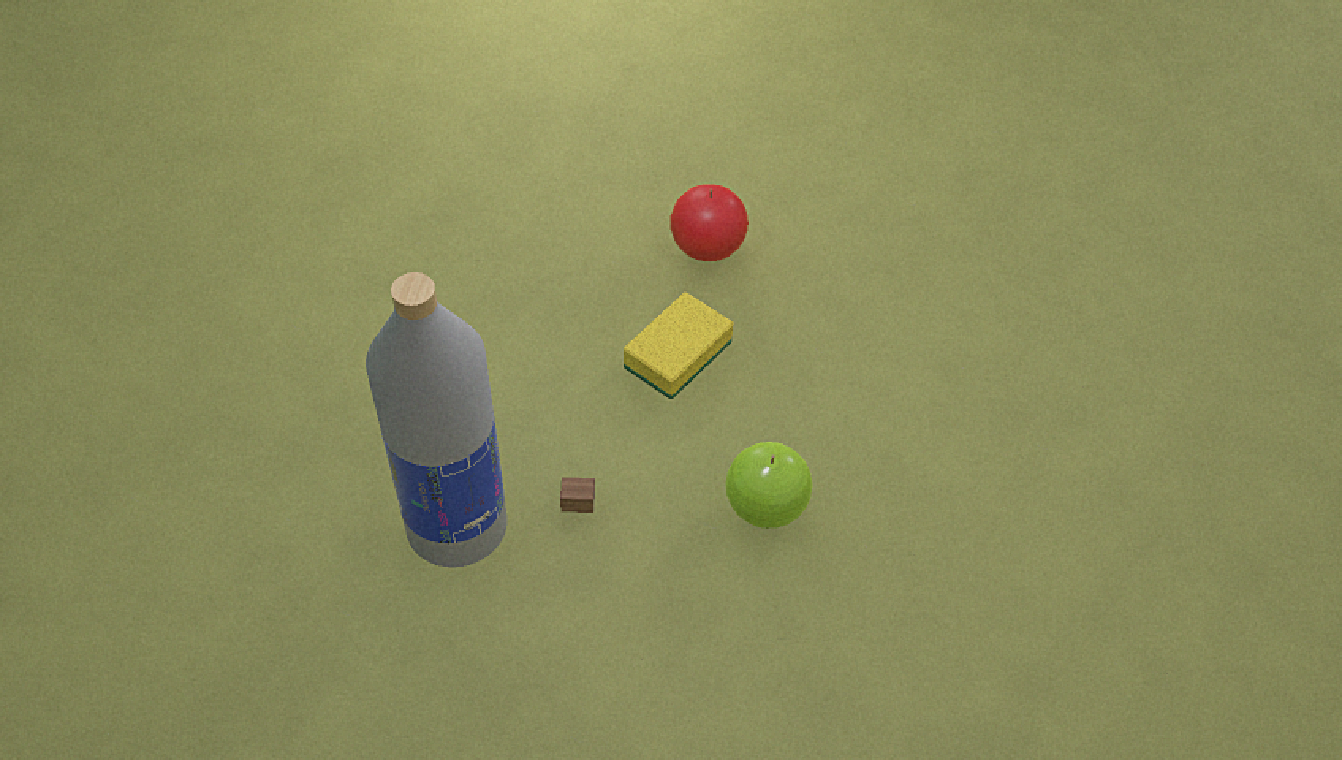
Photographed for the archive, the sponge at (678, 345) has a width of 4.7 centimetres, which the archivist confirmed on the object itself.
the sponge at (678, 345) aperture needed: 4.7 centimetres
